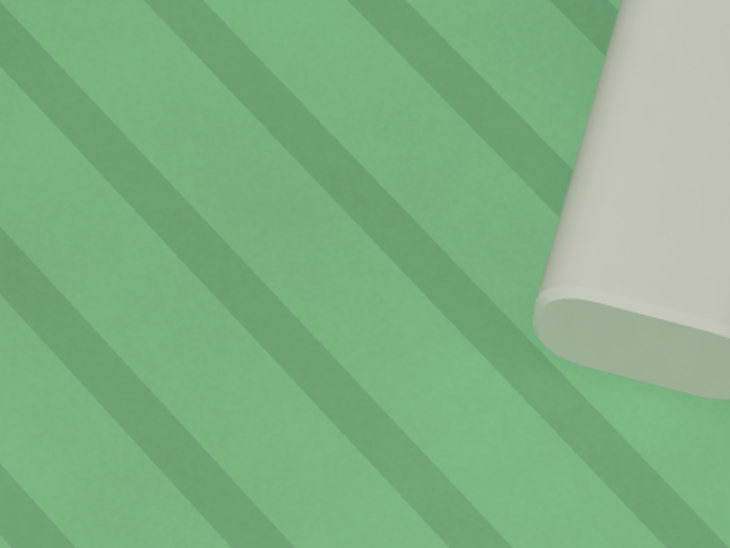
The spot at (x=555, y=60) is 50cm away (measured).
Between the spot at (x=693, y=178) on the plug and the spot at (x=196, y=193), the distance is 6cm.
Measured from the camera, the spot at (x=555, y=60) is 50cm away.
